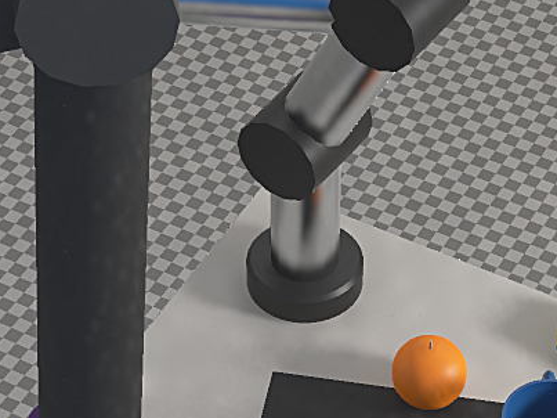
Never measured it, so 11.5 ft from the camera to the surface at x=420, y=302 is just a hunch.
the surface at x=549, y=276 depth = 10.6 ft
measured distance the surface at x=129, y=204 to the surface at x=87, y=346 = 0.4 ft
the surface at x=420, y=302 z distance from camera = 7.6 ft
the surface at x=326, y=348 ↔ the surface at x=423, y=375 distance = 0.4 ft
